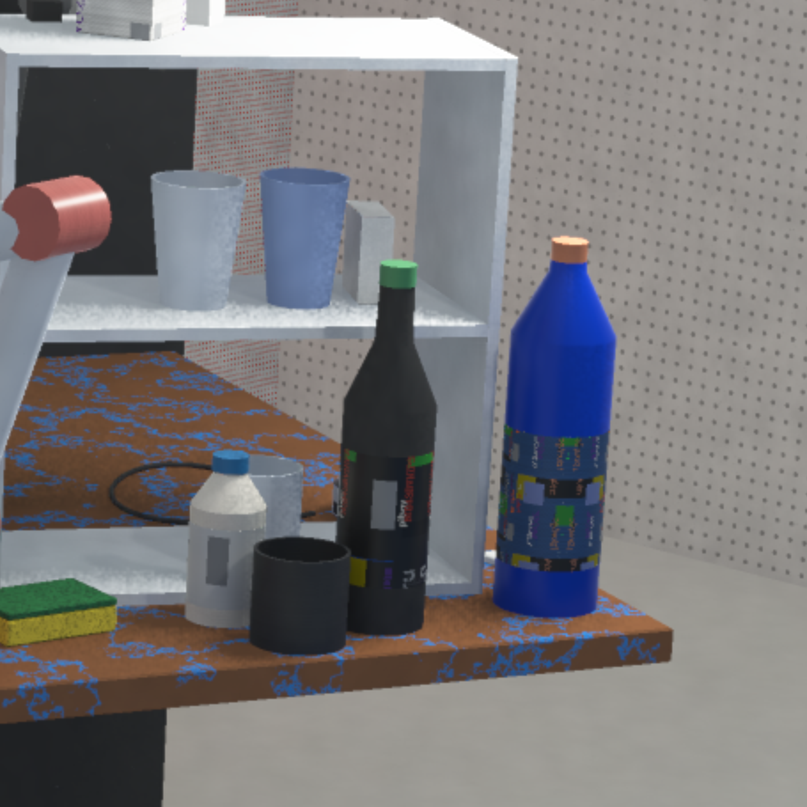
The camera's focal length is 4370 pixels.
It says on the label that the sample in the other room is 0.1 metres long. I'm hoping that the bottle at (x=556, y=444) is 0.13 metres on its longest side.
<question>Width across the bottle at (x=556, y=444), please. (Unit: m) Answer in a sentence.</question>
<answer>It's about 0.09 metres across.</answer>
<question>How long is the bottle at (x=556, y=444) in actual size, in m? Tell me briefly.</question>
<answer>Looks like 0.31 metres.</answer>
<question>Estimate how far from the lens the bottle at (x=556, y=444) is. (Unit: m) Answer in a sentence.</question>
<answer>The depth is 3.6 metres.</answer>
